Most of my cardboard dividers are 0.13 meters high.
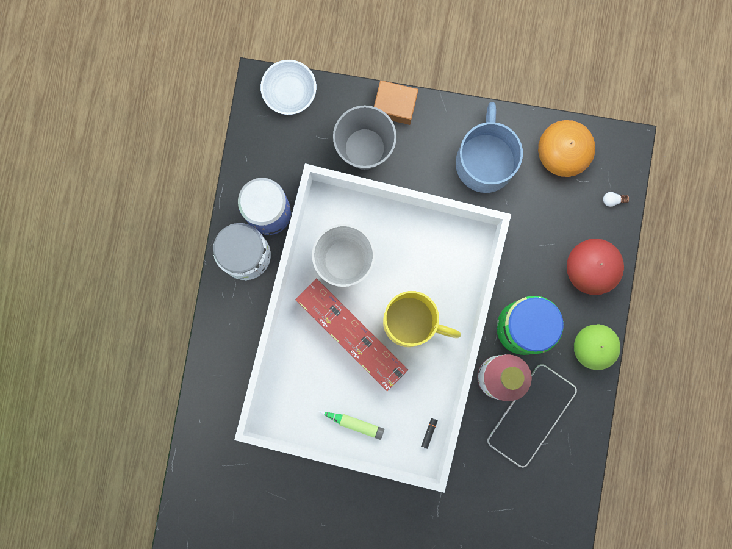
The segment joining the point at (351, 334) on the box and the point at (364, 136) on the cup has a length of 0.3 meters.
